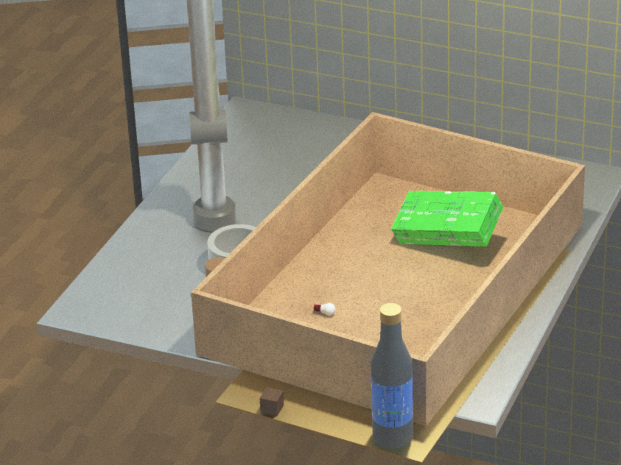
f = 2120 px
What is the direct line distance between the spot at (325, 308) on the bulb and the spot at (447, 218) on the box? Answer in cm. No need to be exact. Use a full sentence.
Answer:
In the real scene, the spot at (325, 308) on the bulb and the spot at (447, 218) on the box are separated by 27 cm, point to point.
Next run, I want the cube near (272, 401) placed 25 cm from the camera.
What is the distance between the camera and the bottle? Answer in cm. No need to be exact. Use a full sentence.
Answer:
Seen from the camera, the bottle lies at a depth of 305 cm.
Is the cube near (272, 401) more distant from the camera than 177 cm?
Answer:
yes
